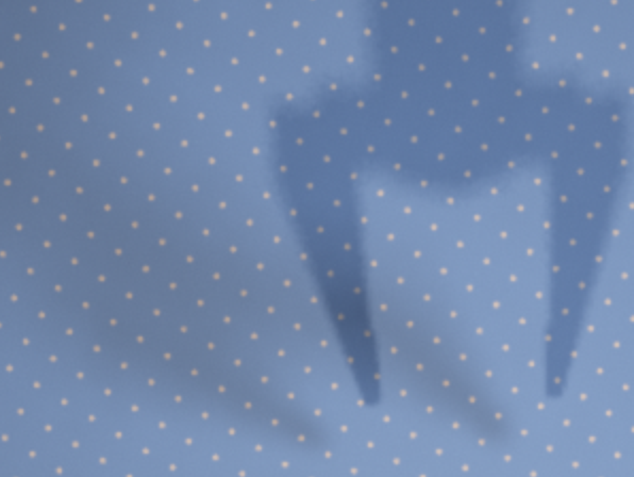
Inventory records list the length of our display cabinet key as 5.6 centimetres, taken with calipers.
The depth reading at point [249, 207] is 21.5 centimetres.
